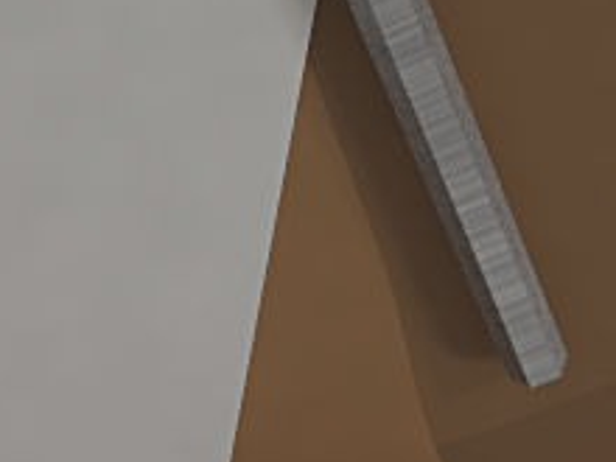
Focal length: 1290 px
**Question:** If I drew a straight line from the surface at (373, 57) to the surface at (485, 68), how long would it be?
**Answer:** About 1.4 cm.

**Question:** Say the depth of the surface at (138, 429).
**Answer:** About 15.8 cm.

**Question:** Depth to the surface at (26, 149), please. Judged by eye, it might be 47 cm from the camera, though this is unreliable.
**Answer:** About 13.7 cm.

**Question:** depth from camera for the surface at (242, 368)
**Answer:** About 15.5 cm.

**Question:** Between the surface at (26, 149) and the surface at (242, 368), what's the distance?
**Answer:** About 3.8 cm.

